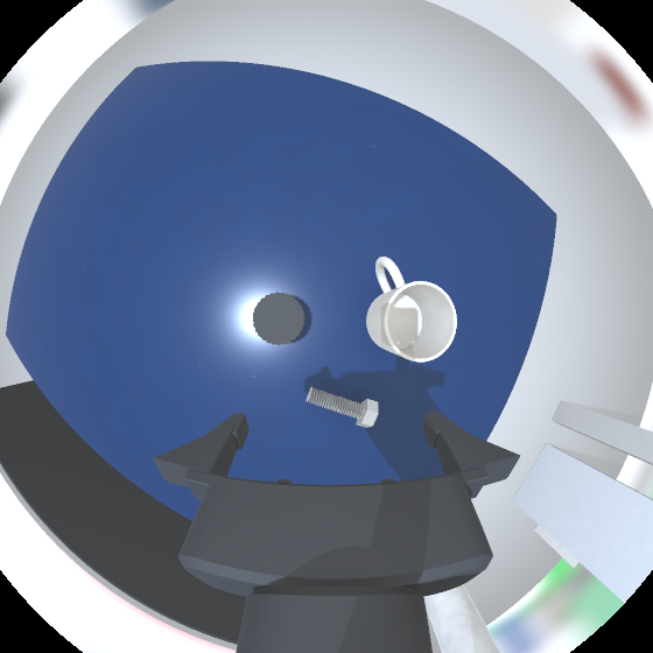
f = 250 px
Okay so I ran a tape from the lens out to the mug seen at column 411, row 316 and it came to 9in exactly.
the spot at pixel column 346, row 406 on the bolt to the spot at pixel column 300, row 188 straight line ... 8in
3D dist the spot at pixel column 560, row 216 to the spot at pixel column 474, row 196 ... 52in
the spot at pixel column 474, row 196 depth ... 9in
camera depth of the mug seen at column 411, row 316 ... 9in
